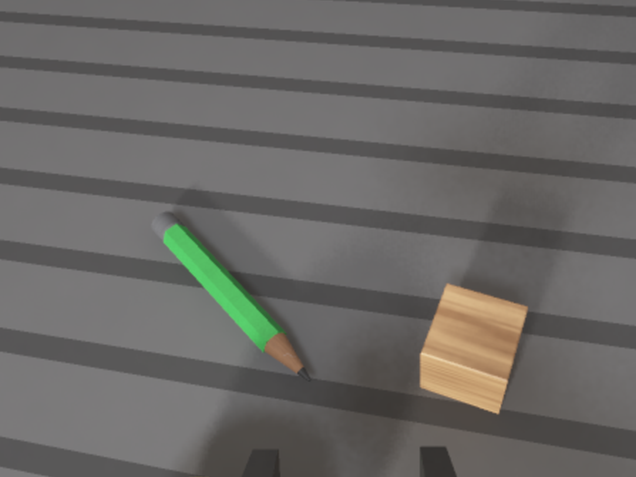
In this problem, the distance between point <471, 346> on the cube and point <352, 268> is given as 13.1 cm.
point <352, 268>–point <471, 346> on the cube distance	13.1 cm.
